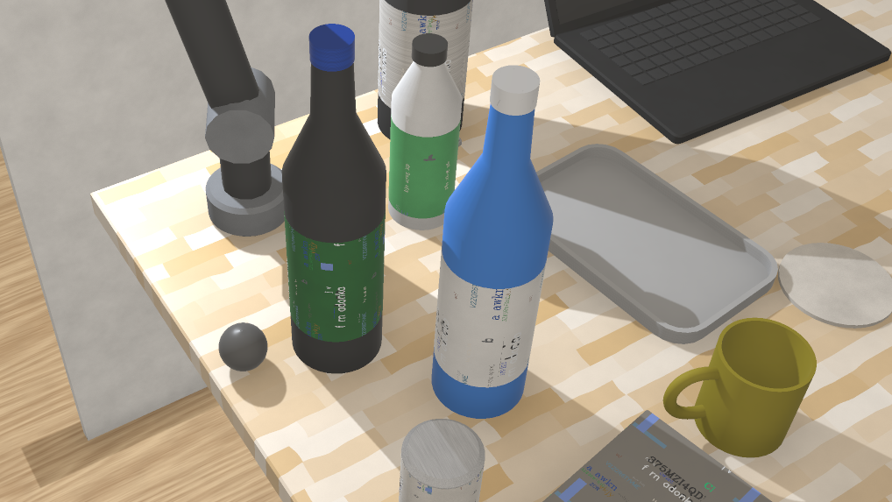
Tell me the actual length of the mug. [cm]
10.7 centimeters

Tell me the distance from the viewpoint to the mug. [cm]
81.8 centimeters

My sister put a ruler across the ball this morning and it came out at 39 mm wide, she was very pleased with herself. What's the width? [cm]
3.9 centimeters

